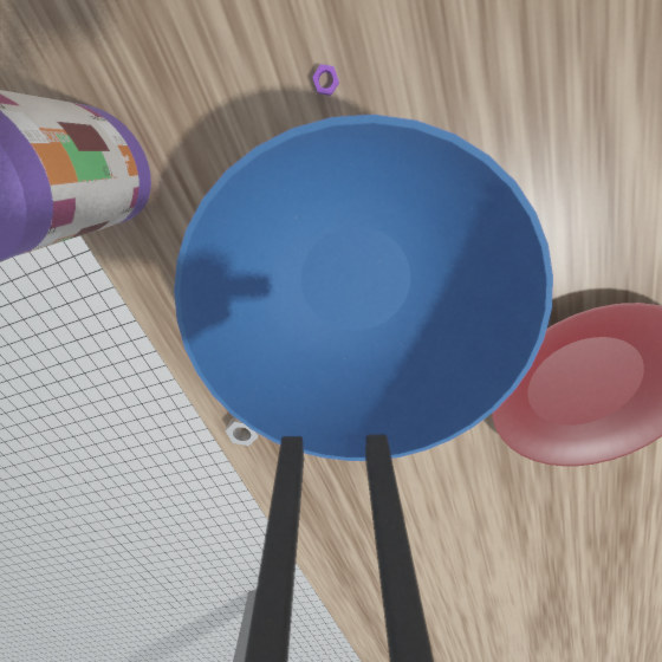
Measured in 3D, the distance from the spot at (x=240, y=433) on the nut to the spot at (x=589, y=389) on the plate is 301 millimetres.
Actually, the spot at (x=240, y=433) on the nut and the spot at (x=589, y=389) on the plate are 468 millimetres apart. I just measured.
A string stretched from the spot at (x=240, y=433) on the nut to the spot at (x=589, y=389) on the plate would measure 468 millimetres.
